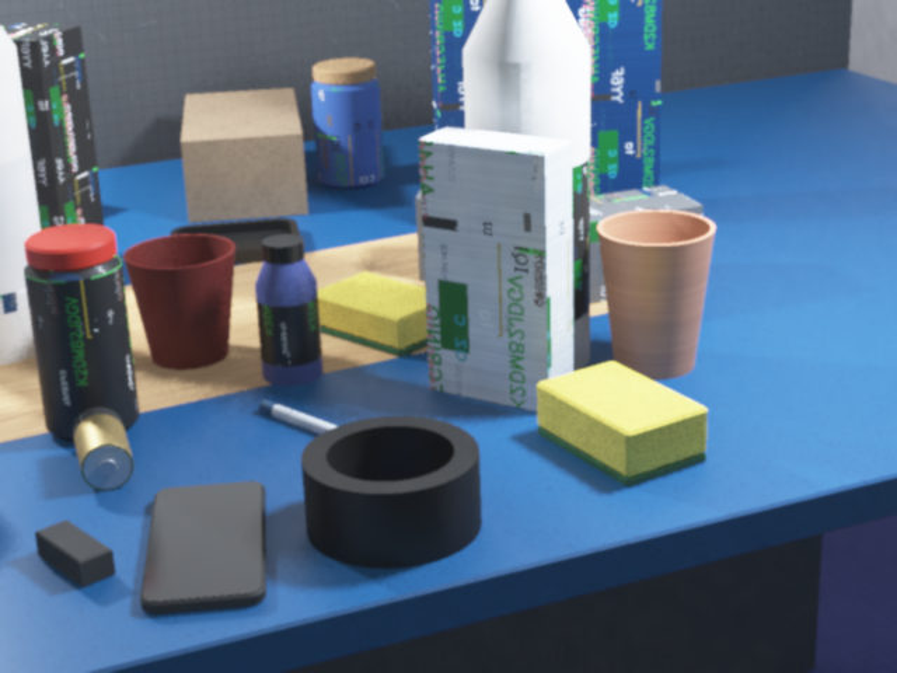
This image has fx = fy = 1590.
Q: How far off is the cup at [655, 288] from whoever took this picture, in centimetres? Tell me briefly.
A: Roughly 111.5 cm from the viewpoint.
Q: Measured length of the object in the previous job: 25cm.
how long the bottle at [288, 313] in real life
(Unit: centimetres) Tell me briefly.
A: Approximately 10.9 cm.
